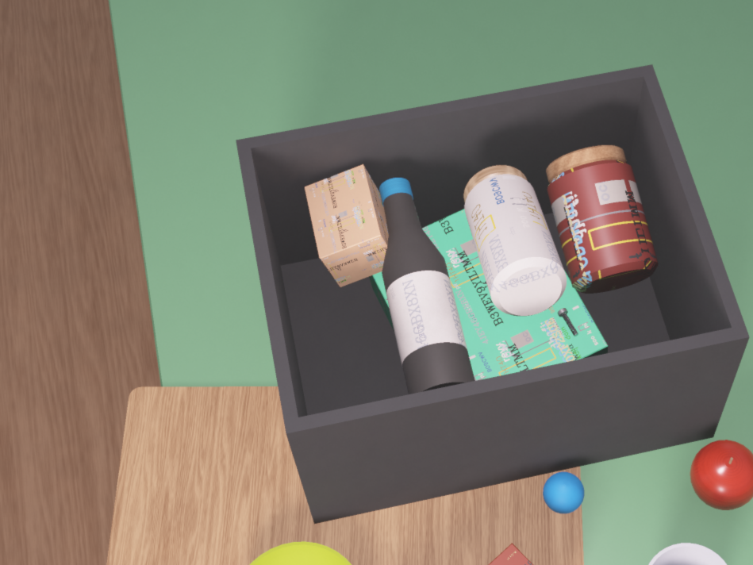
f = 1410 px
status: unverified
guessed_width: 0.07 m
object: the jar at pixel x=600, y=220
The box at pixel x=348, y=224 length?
0.1 m
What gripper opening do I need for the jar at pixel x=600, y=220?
0.08 m
